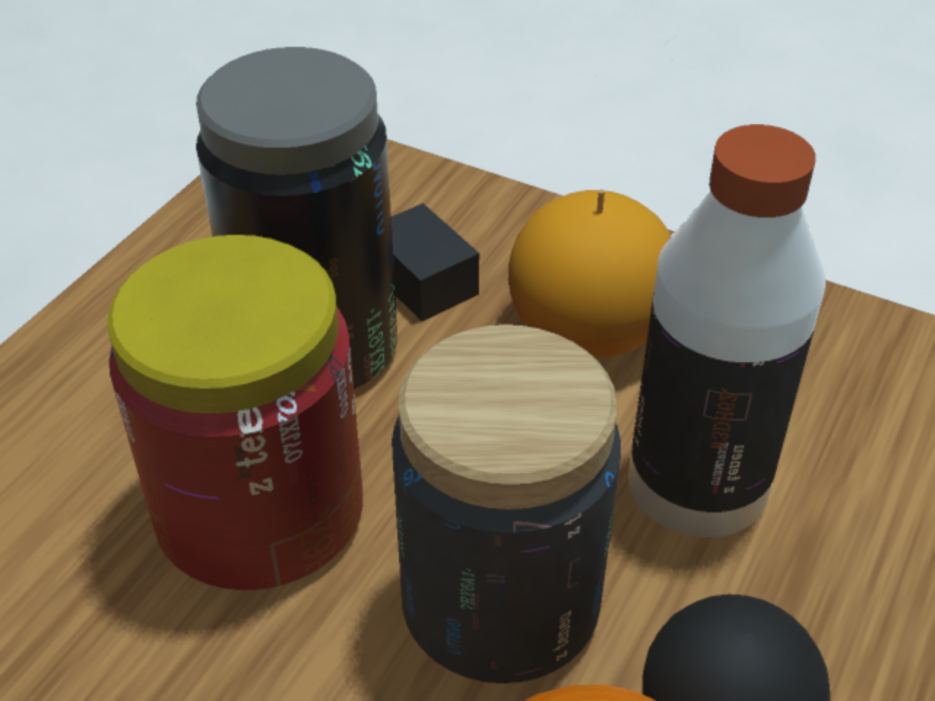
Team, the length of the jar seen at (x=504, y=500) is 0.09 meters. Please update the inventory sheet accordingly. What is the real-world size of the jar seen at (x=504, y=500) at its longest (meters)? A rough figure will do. 0.09 meters.
